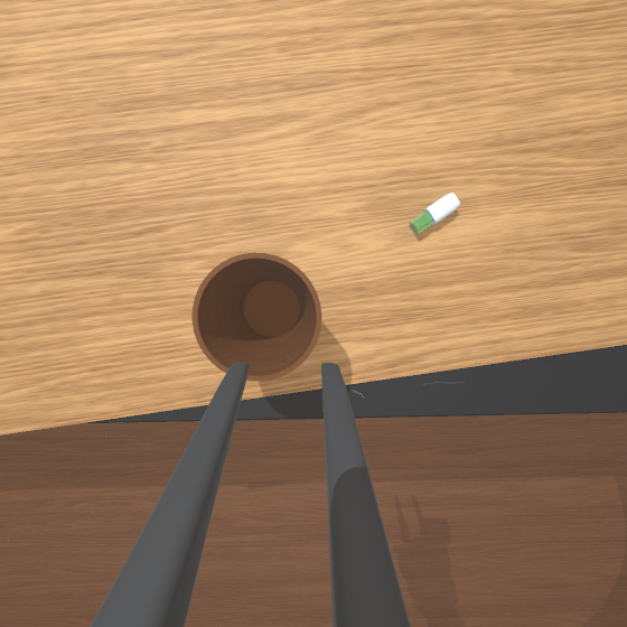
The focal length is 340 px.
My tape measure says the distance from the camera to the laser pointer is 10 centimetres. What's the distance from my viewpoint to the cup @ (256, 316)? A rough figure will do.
27 centimetres
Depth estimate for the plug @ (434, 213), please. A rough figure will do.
26 centimetres
